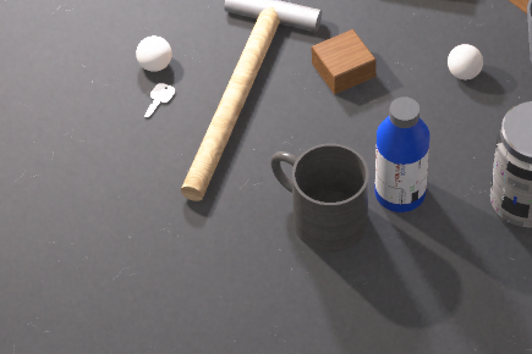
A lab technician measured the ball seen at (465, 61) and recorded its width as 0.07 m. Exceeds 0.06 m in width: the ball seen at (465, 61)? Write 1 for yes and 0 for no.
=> 1
